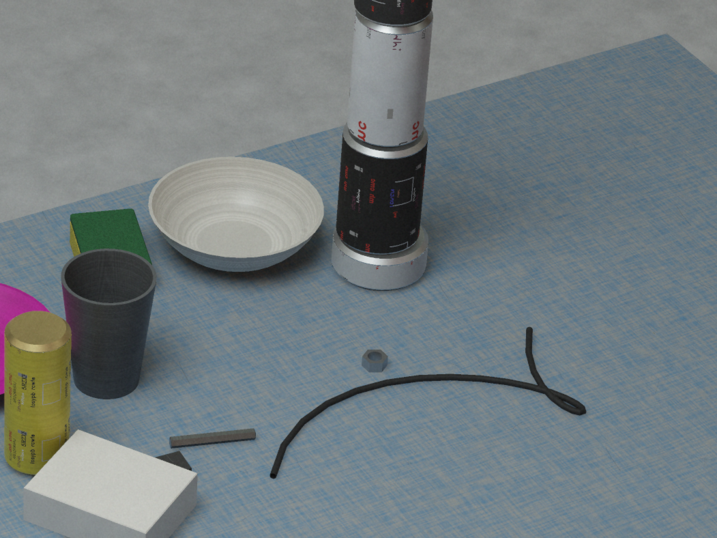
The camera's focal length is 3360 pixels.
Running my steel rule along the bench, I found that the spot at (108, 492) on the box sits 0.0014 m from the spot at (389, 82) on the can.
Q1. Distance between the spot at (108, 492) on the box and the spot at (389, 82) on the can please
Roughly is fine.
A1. It looks closer to 0.4 m, so I'd double-check that 0.0014 m.

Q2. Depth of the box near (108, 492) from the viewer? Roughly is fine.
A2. I'd estimate 2.7 m.

